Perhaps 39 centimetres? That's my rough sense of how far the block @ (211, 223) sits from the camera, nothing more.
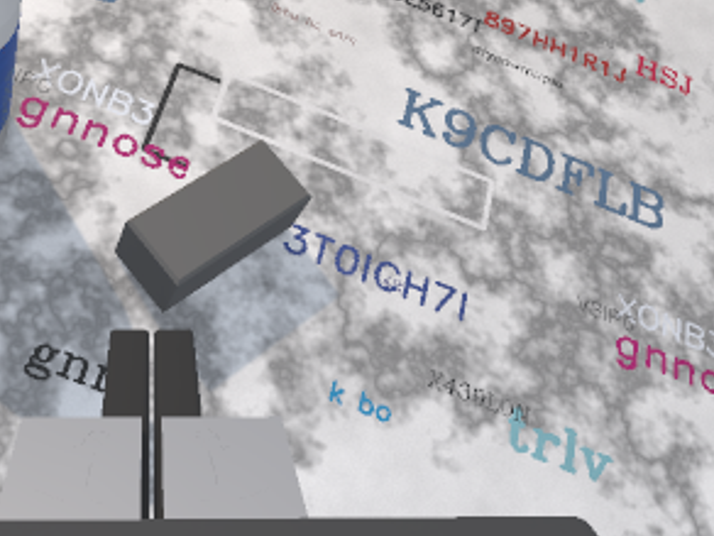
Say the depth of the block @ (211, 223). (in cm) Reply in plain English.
Somewhere near 31.2 centimetres.

